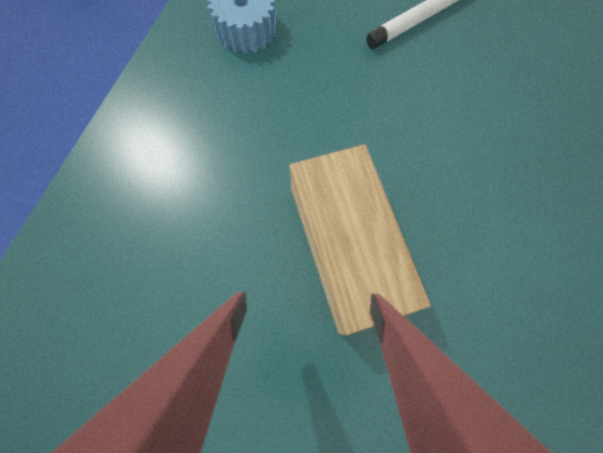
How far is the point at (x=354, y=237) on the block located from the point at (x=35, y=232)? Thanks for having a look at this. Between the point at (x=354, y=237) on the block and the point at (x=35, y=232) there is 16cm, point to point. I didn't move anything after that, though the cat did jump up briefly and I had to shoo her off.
16cm.
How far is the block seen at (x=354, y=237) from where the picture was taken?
Roughly 13cm.
